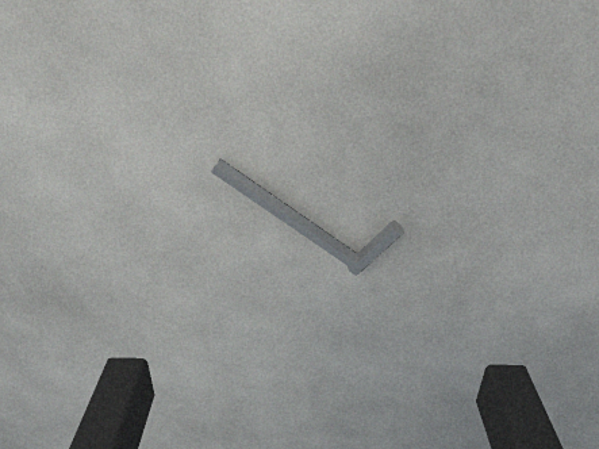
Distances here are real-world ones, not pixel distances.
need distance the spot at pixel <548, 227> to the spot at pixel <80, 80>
16.3 cm
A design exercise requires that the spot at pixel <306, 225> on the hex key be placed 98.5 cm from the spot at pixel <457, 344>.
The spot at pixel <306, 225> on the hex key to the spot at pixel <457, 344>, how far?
8.1 cm
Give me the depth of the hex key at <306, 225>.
18.4 cm
